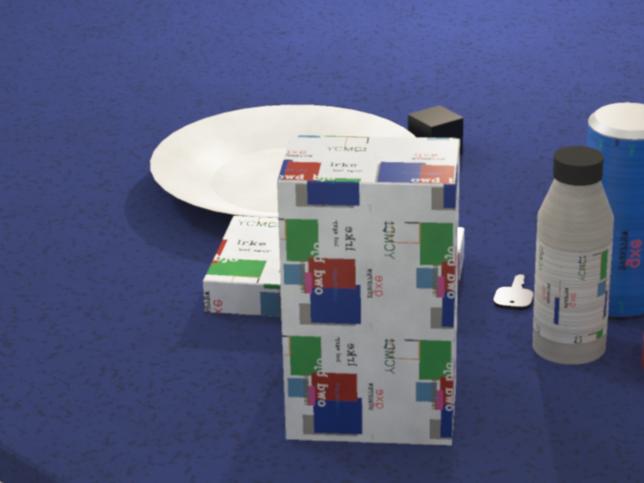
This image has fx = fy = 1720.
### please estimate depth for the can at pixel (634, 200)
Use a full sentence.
The depth of the can at pixel (634, 200) is 107.2 cm.

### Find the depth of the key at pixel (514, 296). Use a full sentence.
Measured from the camera, the key at pixel (514, 296) is 114 cm away.

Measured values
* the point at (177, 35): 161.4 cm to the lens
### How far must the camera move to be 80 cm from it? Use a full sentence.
That would be 81.4 cm.

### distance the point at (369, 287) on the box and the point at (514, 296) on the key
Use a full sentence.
Going straight from the point at (369, 287) on the box to the point at (514, 296) on the key covers 21.9 cm.

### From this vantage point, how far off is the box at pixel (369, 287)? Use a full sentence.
The camera is separated from the box at pixel (369, 287) by 94.5 cm.

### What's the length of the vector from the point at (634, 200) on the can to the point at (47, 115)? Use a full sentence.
The segment joining the point at (634, 200) on the can and the point at (47, 115) has a length of 57.3 cm.

